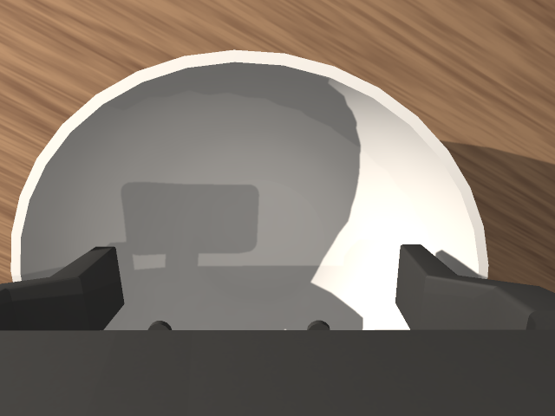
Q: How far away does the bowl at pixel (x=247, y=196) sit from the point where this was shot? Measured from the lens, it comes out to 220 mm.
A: 220 mm
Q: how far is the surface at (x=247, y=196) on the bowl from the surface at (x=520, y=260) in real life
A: 187 mm
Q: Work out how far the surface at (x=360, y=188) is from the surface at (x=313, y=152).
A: 34 mm
